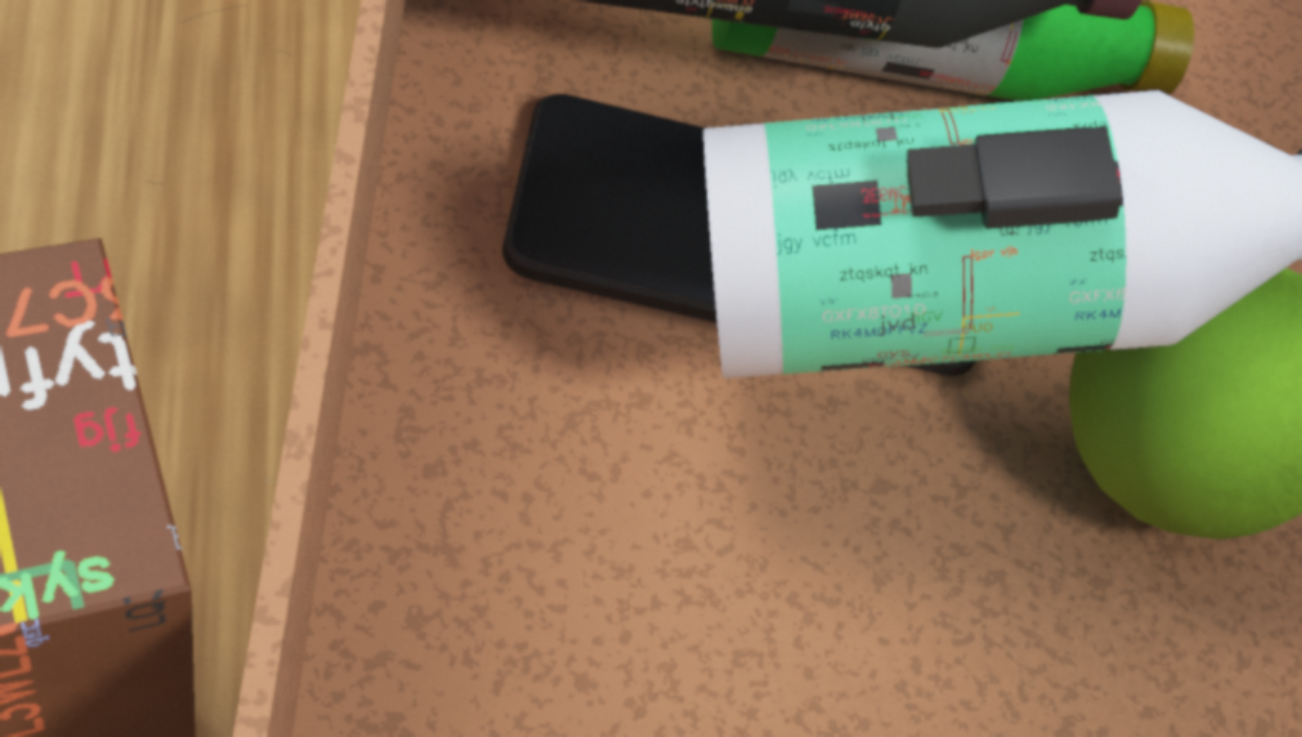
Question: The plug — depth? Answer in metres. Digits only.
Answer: 0.384

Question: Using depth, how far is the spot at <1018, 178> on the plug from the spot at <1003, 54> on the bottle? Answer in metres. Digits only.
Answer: 0.168

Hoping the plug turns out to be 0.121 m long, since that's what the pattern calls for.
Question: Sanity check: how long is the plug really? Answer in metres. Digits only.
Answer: 0.047

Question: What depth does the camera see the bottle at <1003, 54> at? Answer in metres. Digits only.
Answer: 0.539

